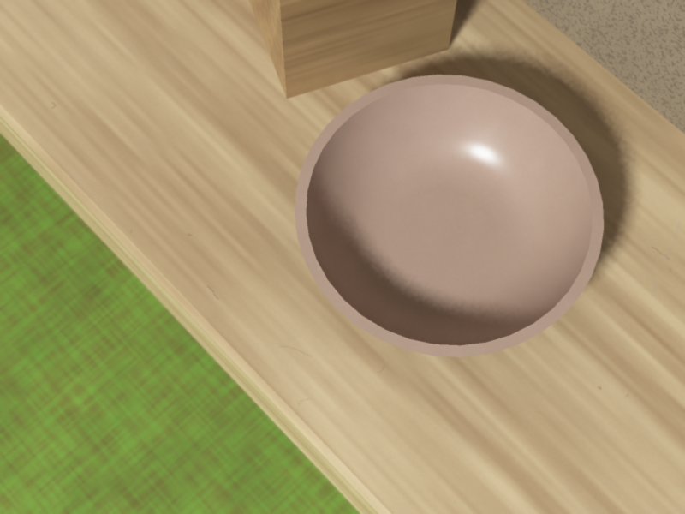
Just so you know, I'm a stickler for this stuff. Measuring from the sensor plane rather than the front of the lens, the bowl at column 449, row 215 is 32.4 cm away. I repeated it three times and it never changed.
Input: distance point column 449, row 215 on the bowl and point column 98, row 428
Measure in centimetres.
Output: 70.4 cm
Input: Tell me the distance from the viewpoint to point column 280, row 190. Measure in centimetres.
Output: 33.1 cm
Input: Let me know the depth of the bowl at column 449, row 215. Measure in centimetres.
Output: 32.4 cm
